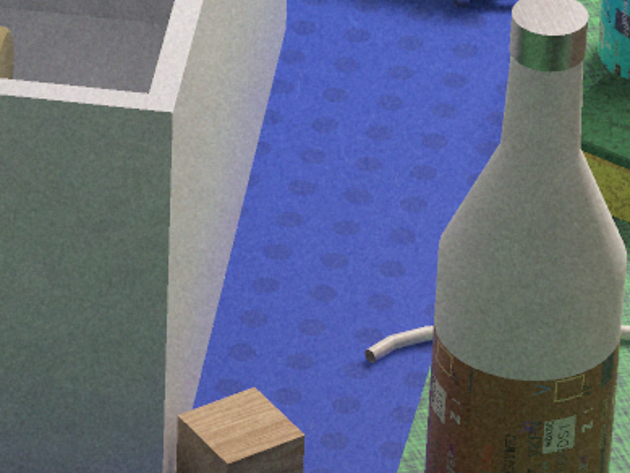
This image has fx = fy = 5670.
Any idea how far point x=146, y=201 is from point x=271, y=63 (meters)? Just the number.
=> 0.38
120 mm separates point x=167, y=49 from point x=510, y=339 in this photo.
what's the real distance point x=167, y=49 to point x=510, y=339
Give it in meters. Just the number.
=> 0.12
